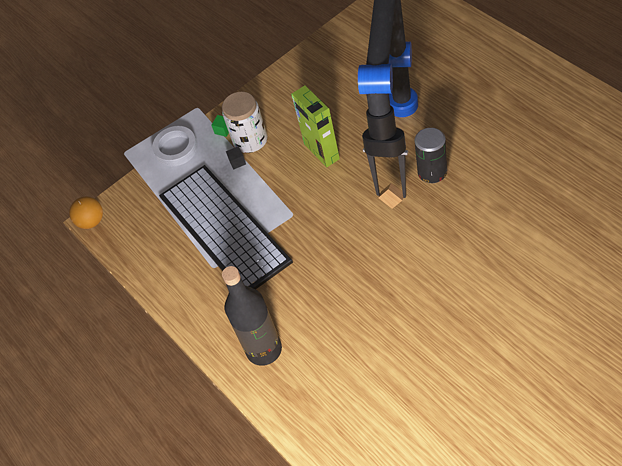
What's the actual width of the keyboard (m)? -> 0.13 meters
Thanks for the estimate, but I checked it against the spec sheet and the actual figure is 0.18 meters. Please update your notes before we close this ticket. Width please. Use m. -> 0.18 meters
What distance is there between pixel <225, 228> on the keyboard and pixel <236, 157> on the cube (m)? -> 0.26 meters
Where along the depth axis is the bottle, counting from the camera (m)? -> 2.32 meters
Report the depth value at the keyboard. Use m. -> 2.79 meters
